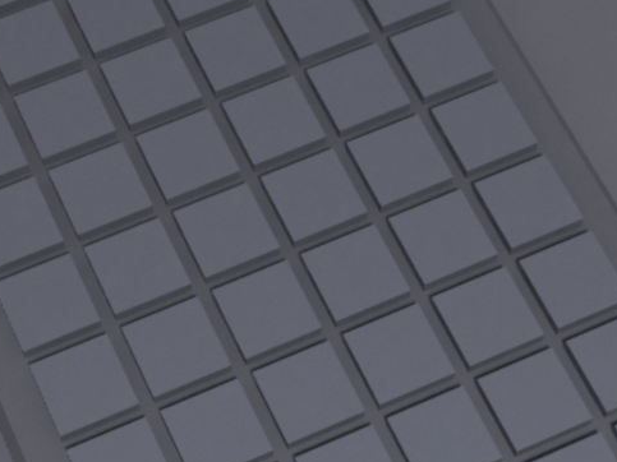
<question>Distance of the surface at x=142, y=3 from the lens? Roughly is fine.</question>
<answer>39 centimeters</answer>
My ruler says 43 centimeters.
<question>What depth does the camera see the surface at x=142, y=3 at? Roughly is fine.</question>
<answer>43 centimeters</answer>
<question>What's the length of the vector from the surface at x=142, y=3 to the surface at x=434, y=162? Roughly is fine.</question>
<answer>8 centimeters</answer>
